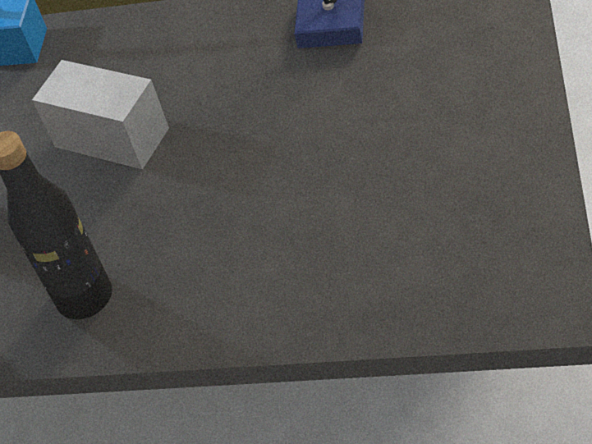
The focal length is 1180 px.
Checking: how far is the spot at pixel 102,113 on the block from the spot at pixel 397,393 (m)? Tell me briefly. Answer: Just about 0.964 m.
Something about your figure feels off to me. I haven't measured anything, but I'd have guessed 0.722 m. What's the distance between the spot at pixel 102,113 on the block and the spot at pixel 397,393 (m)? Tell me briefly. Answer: Around 0.964 m, point to point.
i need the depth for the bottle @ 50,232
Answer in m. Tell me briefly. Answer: 1.057 m or so.
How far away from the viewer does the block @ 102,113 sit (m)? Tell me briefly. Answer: I'd estimate 1.224 m.
